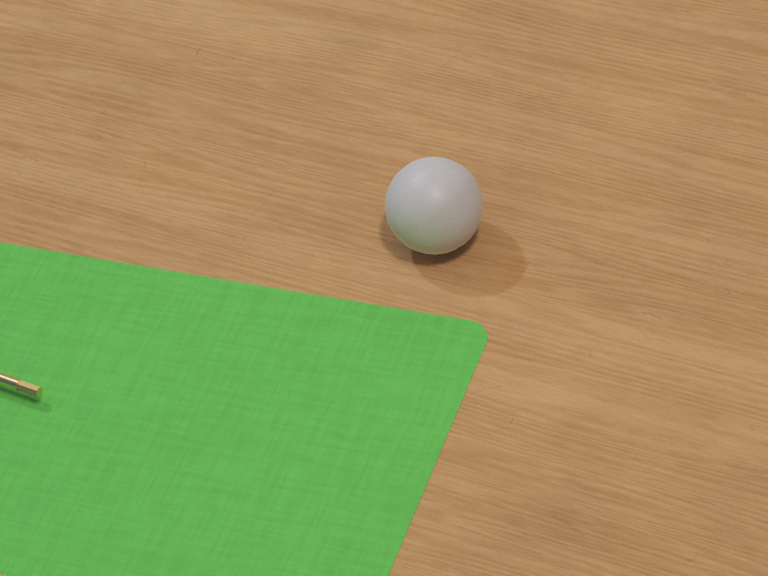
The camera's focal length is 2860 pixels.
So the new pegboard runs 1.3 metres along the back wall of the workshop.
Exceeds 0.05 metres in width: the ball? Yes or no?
No.

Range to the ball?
1.149 metres.

